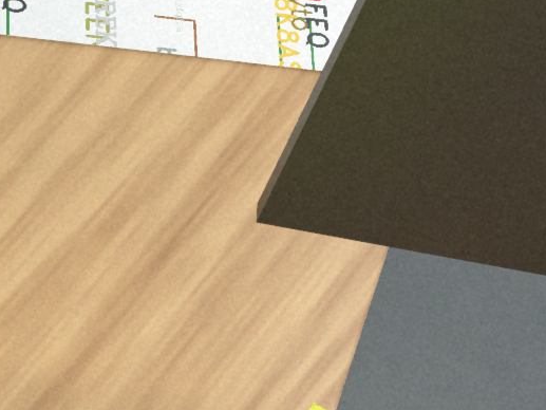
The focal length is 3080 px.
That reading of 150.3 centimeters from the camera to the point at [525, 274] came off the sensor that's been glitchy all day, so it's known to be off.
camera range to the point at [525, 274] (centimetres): 125.2
